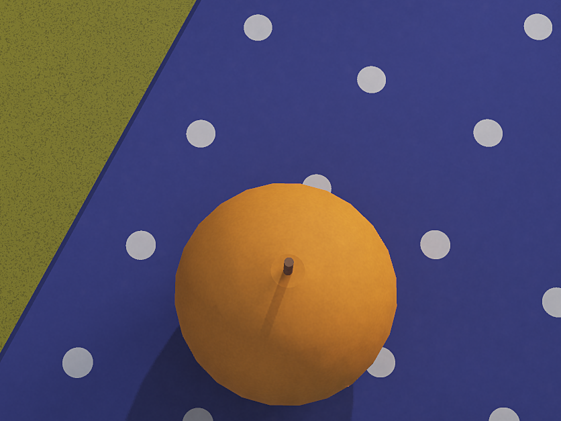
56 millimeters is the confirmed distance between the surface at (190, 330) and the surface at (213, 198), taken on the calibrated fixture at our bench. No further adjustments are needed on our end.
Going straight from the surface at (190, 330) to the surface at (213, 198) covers 56 millimeters.
